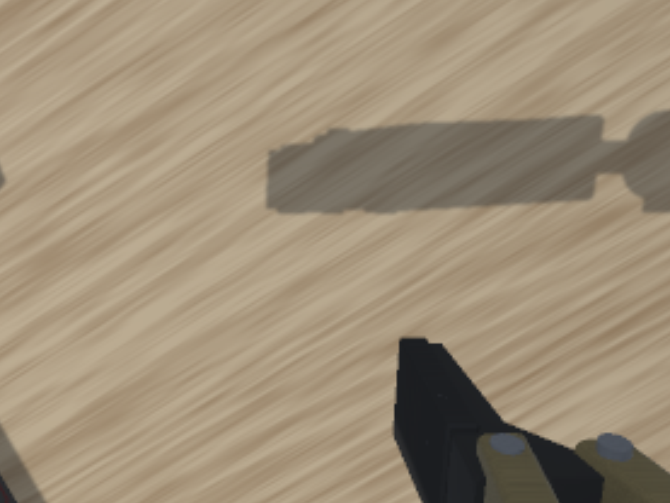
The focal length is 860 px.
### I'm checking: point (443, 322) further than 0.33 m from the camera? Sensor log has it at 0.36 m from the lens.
Yes

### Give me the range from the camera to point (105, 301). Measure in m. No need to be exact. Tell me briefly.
The depth is 0.33 m.

